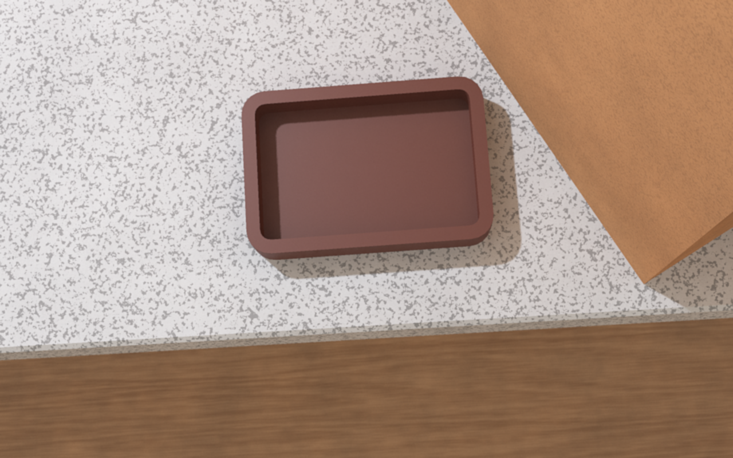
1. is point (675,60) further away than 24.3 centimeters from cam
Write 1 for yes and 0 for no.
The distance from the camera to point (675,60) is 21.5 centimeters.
0
